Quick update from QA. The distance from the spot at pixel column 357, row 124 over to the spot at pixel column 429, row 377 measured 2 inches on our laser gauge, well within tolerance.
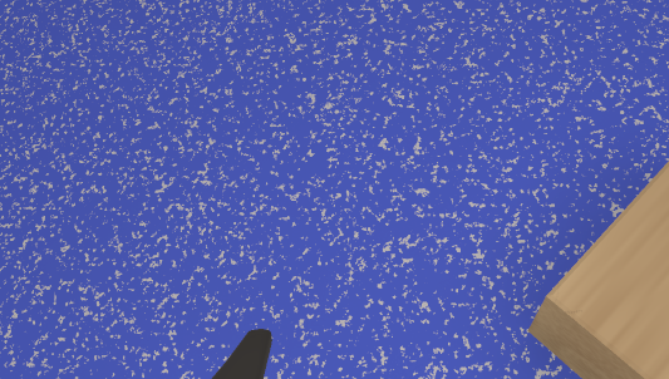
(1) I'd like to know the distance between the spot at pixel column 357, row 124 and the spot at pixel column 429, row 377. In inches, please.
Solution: 2 inches
